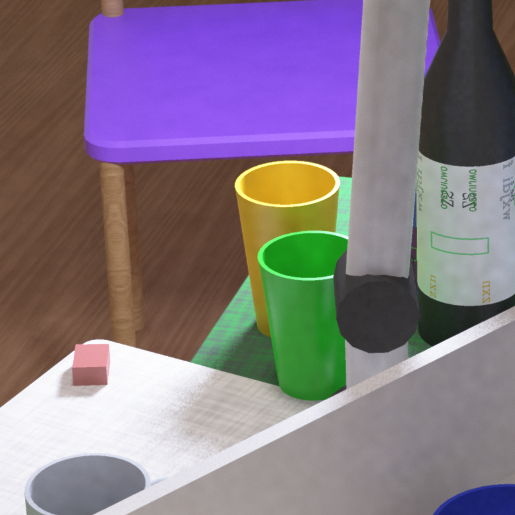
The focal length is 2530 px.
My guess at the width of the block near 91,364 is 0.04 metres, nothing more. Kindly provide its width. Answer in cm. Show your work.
Depth ≈ 179.1 cm
Endpoints: (72, 364), (109, 364)
Apparent size = 109 - 72 = 37 px
Physical size = depth * apparent size / focal length = 179.1 * 37 / 2530 = 2.6 cm
